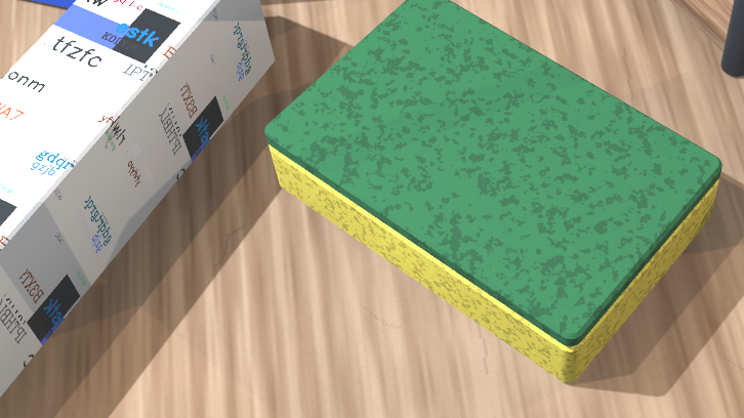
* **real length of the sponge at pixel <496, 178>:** 4 in
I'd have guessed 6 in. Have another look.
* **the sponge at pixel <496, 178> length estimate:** 4 in
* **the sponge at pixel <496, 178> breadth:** 3 in
